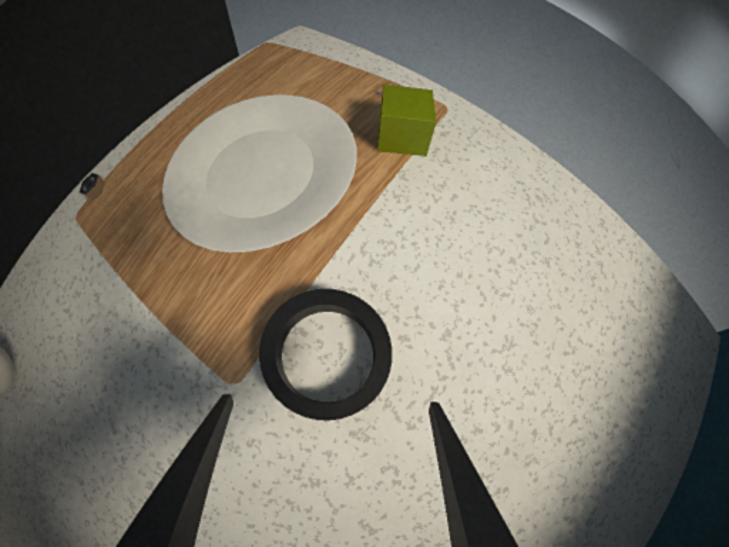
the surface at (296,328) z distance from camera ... 26.7 centimeters
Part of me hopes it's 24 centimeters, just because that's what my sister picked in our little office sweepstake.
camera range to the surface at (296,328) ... 26.7 centimeters
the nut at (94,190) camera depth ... 30 centimeters
